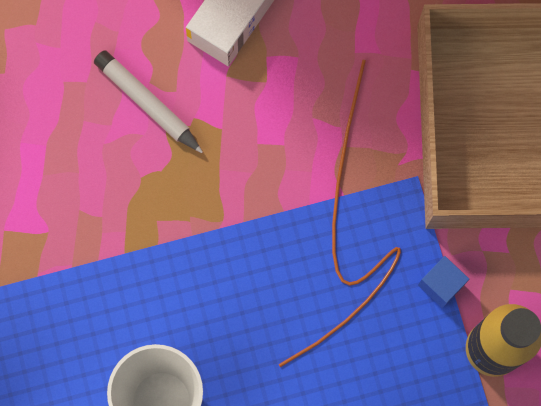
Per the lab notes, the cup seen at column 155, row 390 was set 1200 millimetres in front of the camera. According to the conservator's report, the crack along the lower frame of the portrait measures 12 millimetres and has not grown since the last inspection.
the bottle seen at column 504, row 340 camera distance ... 1097 millimetres
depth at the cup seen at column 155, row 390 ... 1200 millimetres
